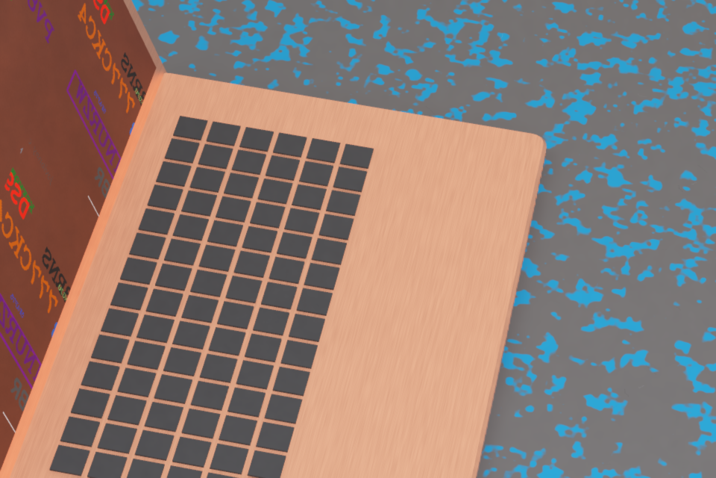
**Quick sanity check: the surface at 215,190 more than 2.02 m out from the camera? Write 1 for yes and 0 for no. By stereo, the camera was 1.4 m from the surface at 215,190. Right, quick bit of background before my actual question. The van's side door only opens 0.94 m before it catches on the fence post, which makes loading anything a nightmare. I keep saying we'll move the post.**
0

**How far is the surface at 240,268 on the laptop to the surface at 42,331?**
about 0.12 m

